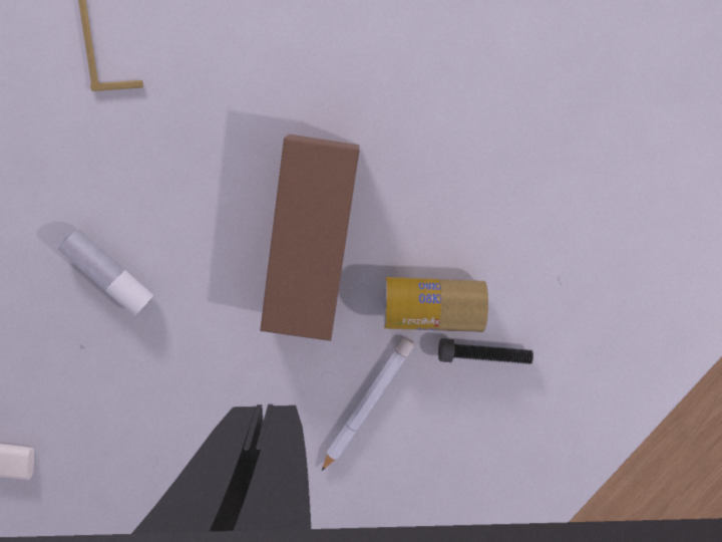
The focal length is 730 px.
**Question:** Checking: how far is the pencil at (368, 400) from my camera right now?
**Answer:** 0.387m.

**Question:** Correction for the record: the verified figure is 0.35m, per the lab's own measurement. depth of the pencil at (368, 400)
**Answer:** 0.35m.

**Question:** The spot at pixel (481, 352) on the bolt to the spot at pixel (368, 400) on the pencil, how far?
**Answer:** 0.059m.

